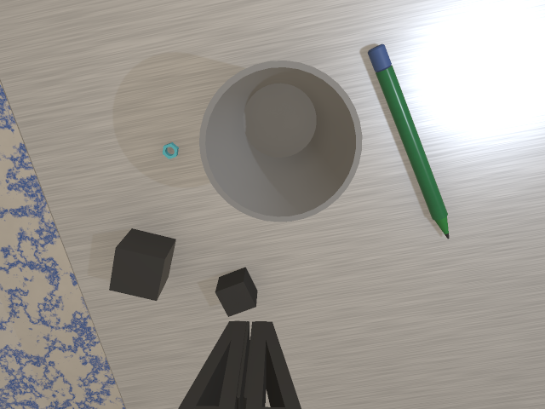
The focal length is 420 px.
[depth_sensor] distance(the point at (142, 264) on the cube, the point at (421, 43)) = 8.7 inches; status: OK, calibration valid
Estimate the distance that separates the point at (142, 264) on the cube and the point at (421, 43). 8.7 inches
